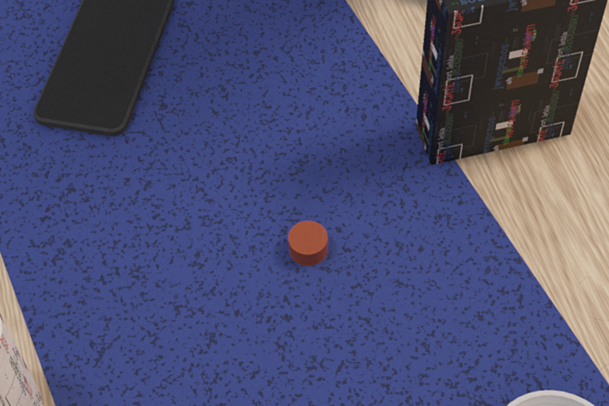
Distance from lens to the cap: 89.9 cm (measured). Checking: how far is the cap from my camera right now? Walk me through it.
Distance = 89.9 cm (from the question)
No estimate is needed, so the answer is 89.9 cm.
